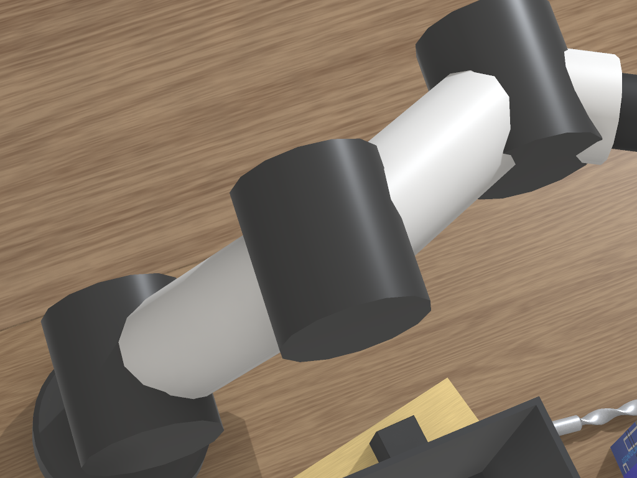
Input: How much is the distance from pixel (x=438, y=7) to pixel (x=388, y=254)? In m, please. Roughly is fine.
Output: 1.5 m or so.
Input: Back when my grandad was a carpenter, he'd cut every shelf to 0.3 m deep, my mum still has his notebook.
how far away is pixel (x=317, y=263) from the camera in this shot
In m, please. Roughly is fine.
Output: About 1.2 m.
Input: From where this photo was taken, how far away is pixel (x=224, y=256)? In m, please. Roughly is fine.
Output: The camera is 1.3 m from pixel (x=224, y=256).
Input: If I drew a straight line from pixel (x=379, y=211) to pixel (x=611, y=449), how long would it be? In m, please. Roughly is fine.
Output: Looks like 0.4 m.
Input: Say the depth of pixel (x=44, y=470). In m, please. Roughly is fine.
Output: Roughly 1.5 m.
